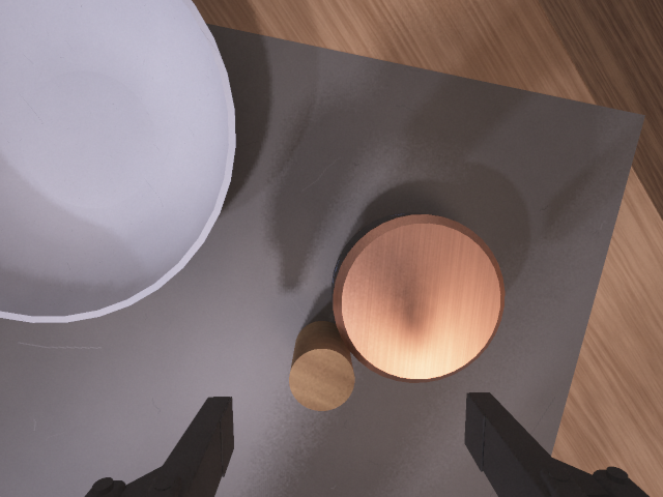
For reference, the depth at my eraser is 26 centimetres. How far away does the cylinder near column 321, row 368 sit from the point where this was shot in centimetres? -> 18.1 centimetres
